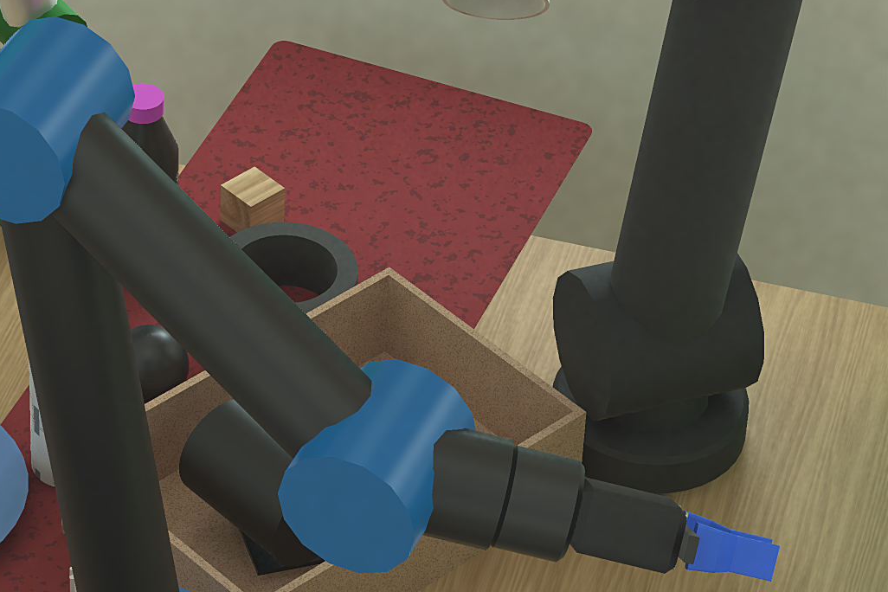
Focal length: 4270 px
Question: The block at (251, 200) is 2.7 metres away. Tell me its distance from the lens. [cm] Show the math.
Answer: Depth: about 270.0 cm (given)
No estimate is needed, so the answer is 270.0 cm.
